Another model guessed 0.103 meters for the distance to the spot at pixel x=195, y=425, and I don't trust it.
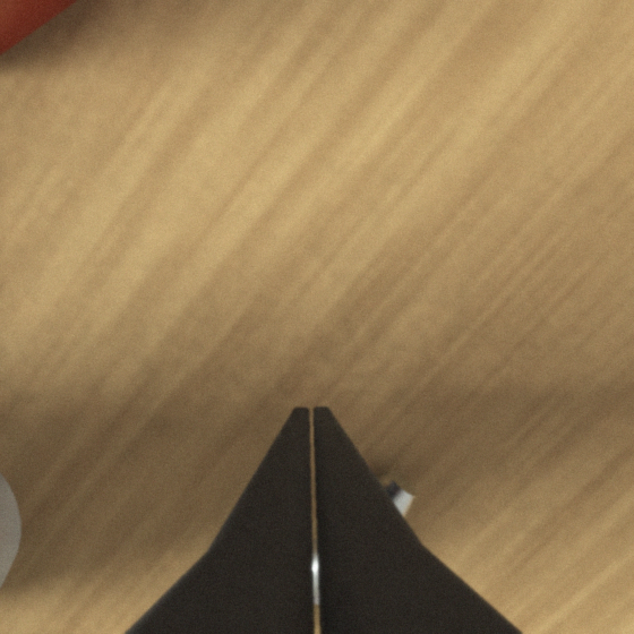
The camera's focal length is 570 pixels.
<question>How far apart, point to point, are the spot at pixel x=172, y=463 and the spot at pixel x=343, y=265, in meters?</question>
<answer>0.056 meters</answer>
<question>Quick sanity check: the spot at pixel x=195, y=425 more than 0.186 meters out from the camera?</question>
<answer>no</answer>
